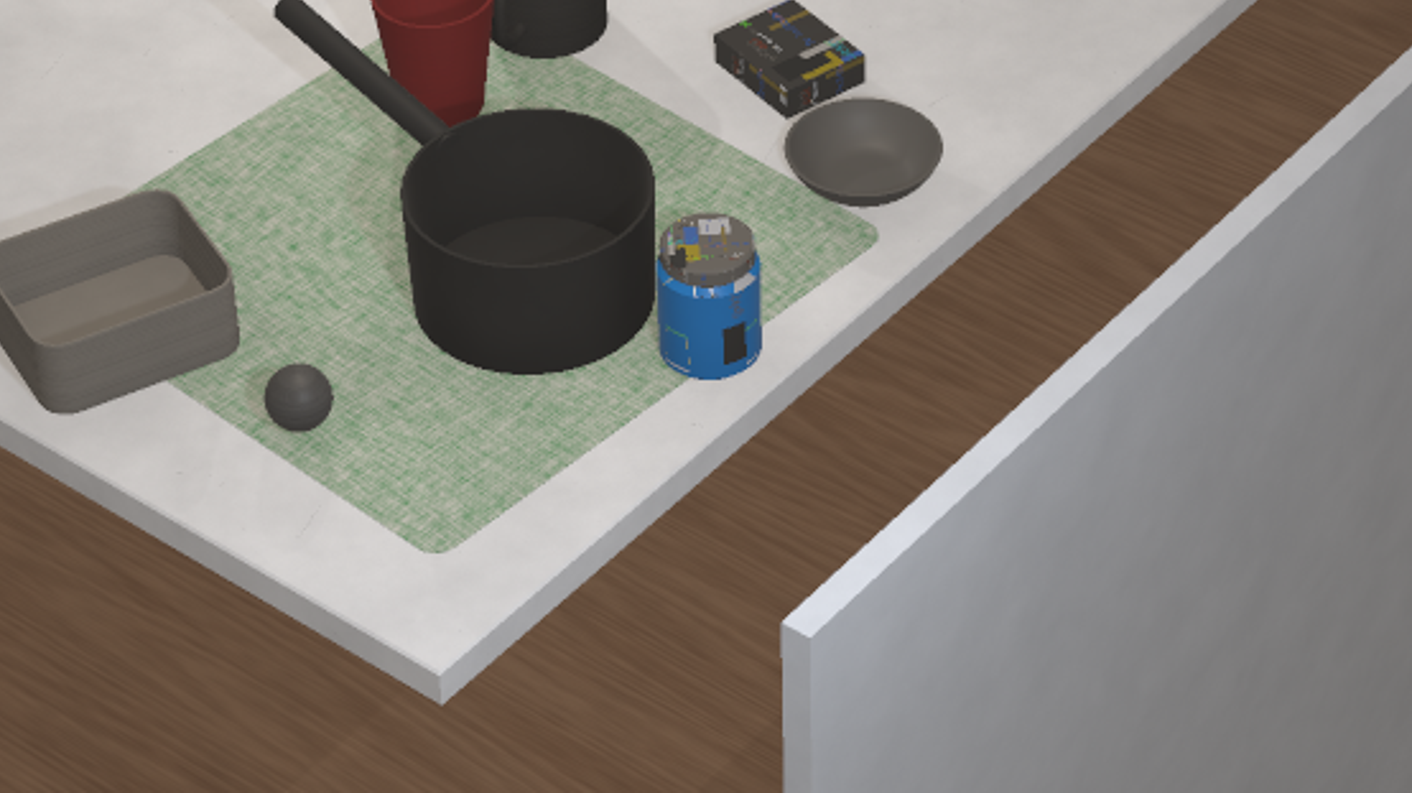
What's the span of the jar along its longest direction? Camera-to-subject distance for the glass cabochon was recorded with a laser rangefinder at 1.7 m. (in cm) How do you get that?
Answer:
Depth: about 280.8 cm
Edge pixels: (705, 212), (712, 378)
Size in pixels = sqrt((712 - 705)^2 + (378 - 212)^2) = 166 px
Focal length: about 4260 px
Physical size = depth * size in pixels / focal length = 280.8 * 166 / 4260 = 10.9 cm
